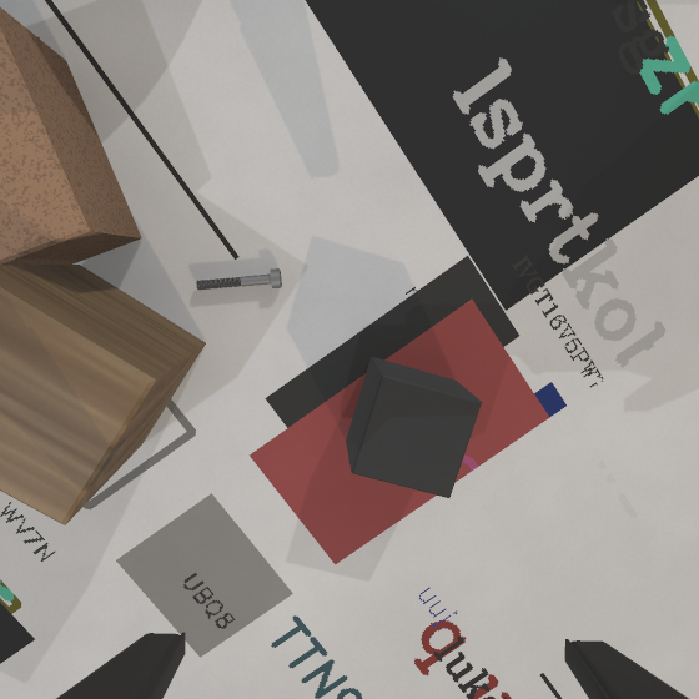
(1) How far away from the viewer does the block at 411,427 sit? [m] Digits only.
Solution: 0.143
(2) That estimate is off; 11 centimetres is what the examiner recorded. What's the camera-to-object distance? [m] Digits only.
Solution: 0.11
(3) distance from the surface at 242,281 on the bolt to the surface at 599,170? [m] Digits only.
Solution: 0.086
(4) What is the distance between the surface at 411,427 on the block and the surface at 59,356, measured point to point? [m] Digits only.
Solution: 0.065
